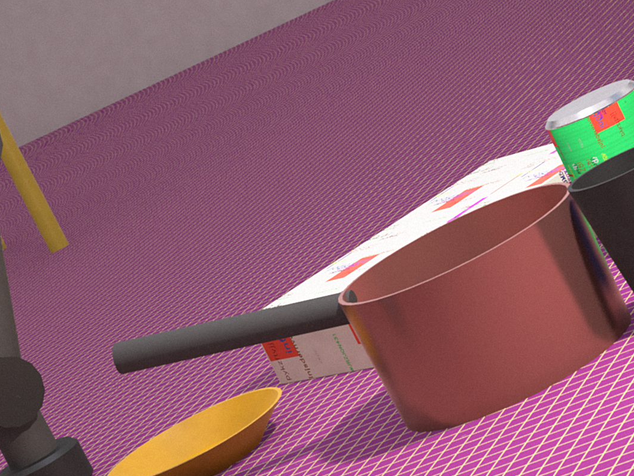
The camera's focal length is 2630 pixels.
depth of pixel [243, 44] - 5.59 meters
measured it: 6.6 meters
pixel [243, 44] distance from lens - 6.6 meters
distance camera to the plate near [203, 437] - 2.32 meters
